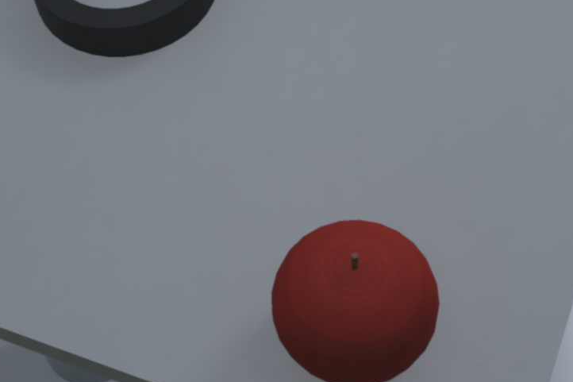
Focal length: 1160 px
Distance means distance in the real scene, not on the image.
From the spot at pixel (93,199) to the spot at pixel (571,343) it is 41.8 cm.
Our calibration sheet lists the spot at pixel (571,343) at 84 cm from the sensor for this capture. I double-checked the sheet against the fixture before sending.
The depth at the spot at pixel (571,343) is 84 cm.
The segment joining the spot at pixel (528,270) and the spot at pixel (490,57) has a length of 12.3 cm.
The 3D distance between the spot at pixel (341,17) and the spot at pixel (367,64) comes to 3.4 cm.
